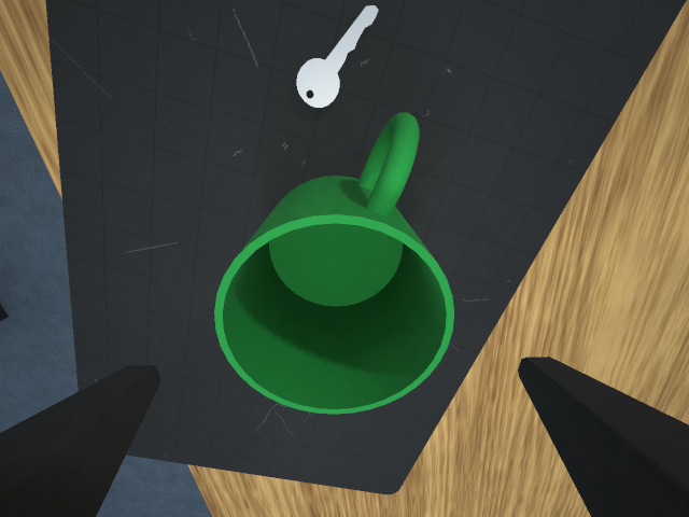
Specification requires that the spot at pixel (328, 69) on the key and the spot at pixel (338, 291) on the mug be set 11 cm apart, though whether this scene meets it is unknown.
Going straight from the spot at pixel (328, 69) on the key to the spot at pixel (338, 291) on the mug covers 12.9 cm.
